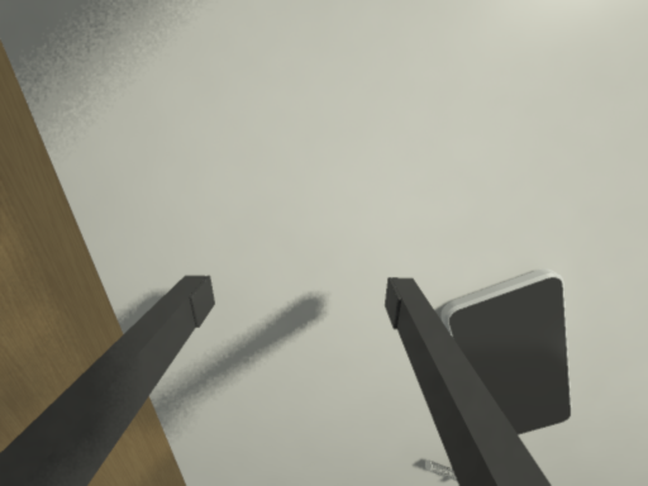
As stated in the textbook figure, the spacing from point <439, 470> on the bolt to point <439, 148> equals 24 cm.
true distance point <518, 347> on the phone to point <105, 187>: 23.5 cm
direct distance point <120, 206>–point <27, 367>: 128.3 cm
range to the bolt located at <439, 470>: 19.8 cm
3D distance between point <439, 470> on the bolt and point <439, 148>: 24 cm
